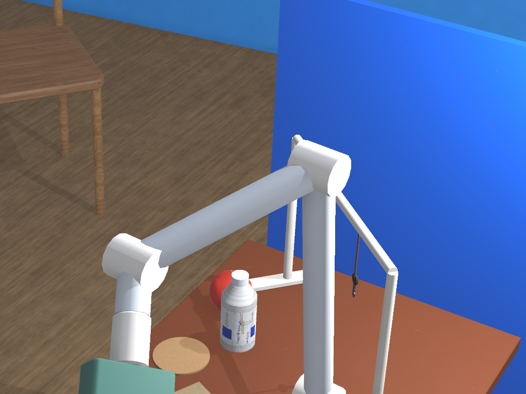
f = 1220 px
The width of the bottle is 0.06 m.
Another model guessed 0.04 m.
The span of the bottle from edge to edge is 0.06 m.
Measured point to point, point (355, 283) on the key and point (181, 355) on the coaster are 0.35 m apart.
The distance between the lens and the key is 2 m.
